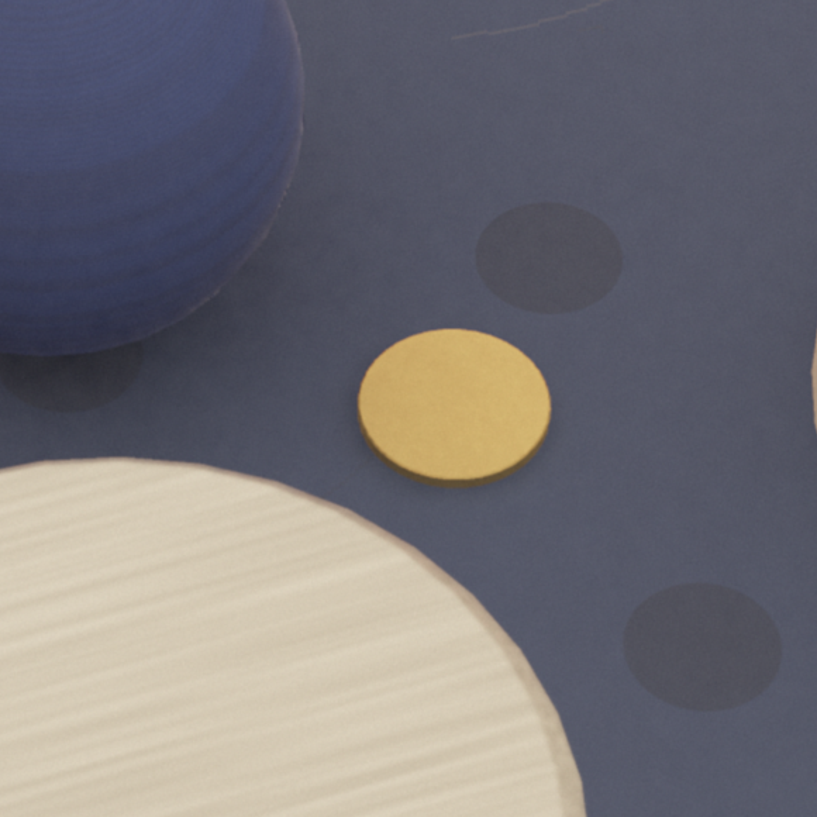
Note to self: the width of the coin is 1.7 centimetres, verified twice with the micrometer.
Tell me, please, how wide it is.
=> 1.7 centimetres
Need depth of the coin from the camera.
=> ~39.7 centimetres
